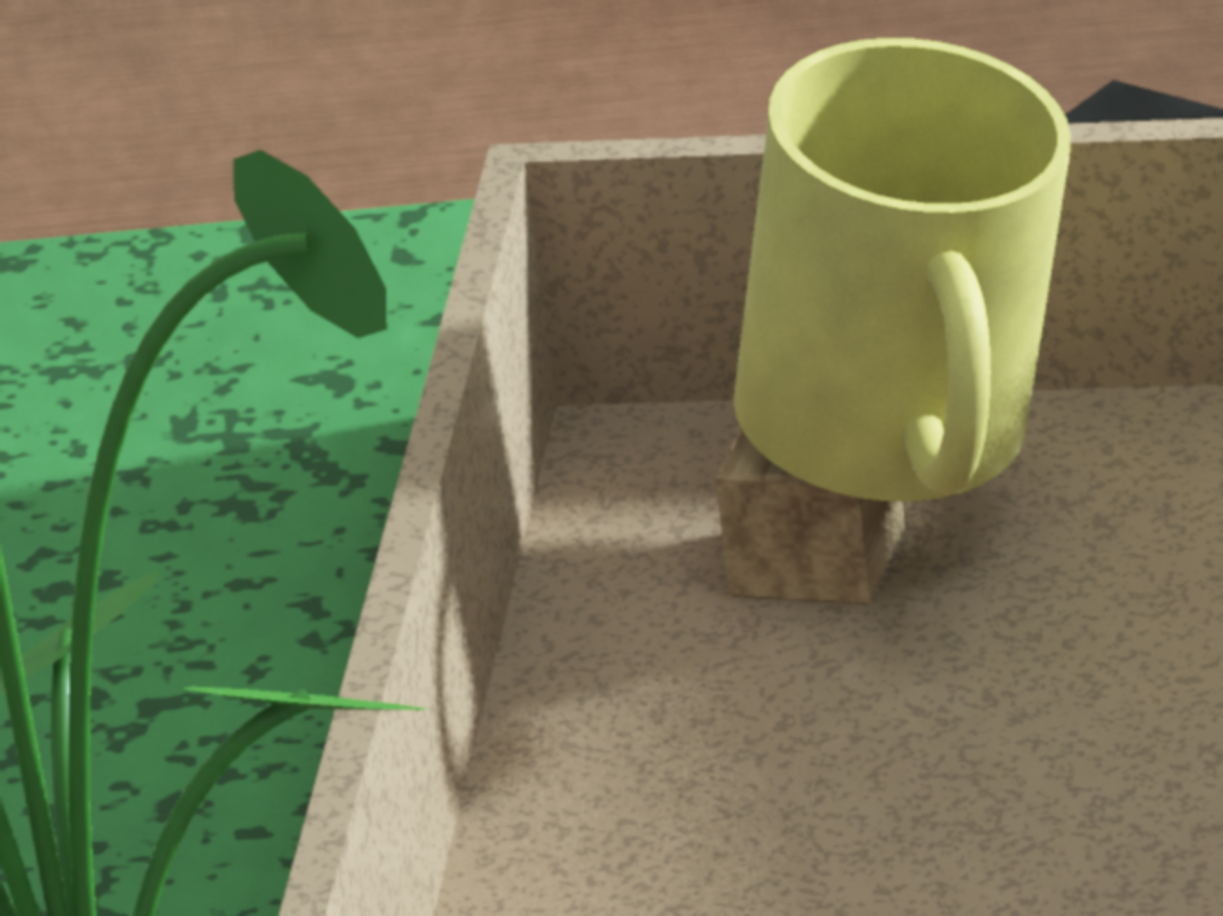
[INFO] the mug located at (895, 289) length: 0.4 feet
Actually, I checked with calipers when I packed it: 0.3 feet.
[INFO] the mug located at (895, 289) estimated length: 0.3 feet
